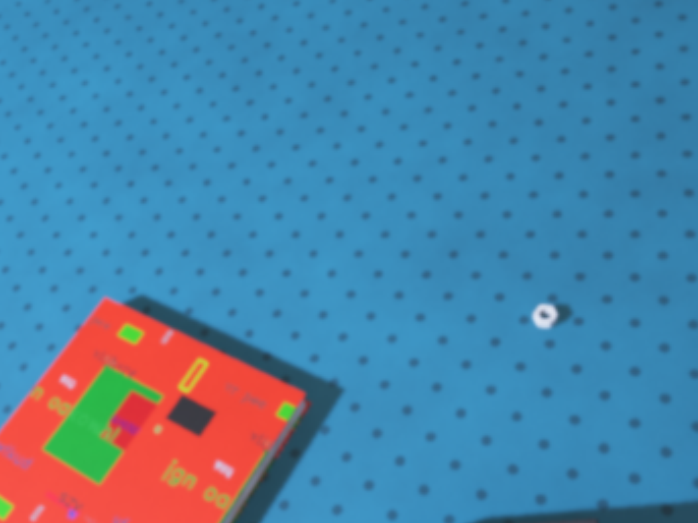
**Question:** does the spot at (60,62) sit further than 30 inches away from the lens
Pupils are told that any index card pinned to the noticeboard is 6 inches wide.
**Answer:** no

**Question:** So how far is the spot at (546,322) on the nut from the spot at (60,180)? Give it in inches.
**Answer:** Around 13 inches.

